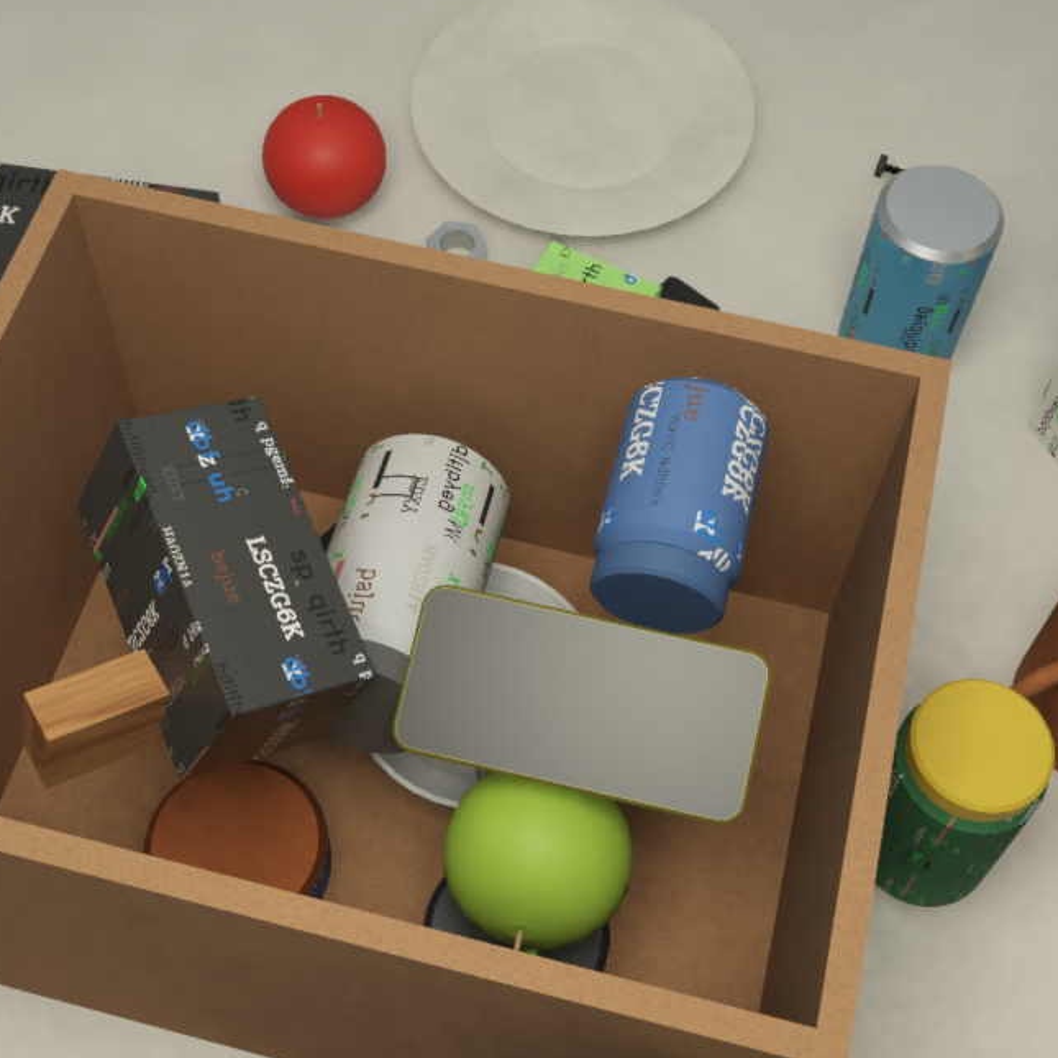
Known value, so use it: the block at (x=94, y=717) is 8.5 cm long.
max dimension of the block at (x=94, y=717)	8.5 cm
